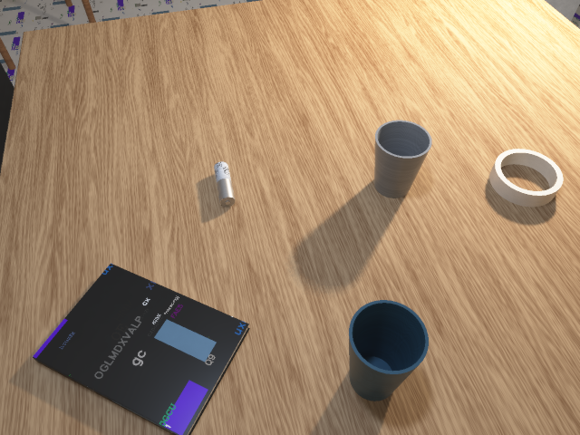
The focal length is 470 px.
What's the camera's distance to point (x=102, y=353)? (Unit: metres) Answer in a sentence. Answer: That's 0.509 m.
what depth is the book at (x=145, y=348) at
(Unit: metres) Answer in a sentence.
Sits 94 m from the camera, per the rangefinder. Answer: That 94 m doesn't fit this picture. I'd estimate 0.513 m.
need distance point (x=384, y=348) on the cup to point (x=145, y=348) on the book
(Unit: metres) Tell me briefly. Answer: 0.258 m
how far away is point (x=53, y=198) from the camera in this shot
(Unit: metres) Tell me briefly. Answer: 0.664 m from the camera.
